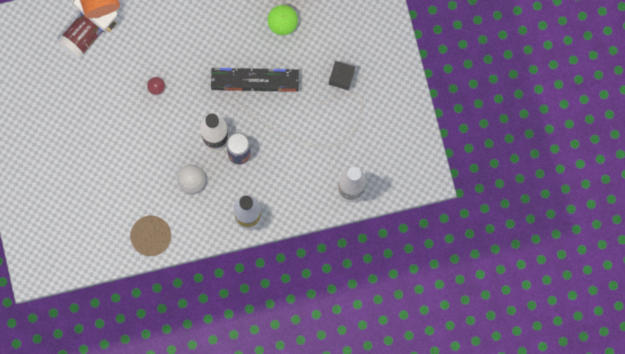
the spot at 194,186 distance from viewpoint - 4.3 metres.
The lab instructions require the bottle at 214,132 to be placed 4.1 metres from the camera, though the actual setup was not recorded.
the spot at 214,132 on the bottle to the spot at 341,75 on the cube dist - 0.4 metres.
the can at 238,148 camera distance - 4.2 metres.
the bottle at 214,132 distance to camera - 4.2 metres.
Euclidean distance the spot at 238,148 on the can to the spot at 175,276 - 1.1 metres.
